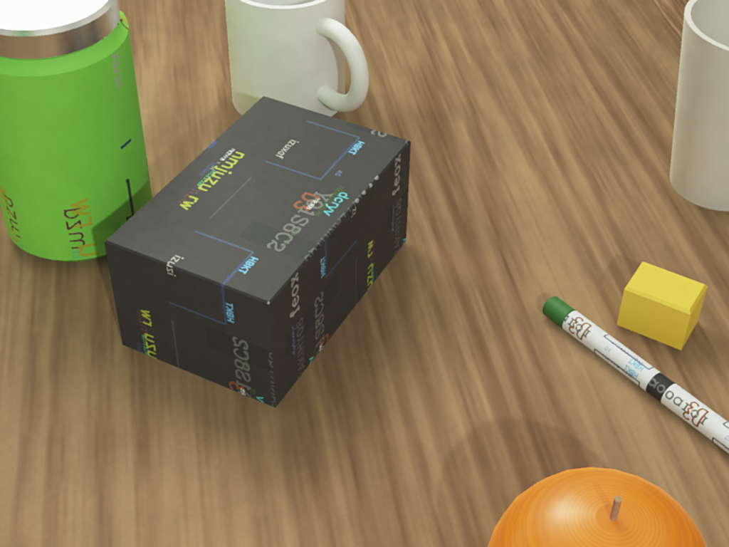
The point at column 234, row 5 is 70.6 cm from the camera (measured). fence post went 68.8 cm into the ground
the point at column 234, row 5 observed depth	70.6 cm
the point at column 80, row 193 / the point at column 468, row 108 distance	27.8 cm
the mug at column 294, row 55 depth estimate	71.4 cm
